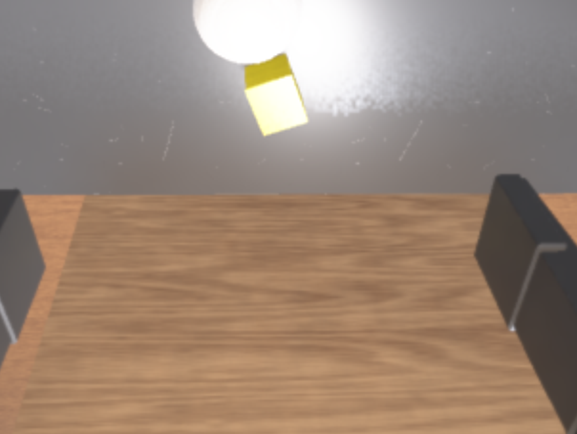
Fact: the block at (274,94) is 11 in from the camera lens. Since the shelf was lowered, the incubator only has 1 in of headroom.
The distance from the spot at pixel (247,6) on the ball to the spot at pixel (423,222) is 25 in.
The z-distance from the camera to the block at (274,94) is 11 in.
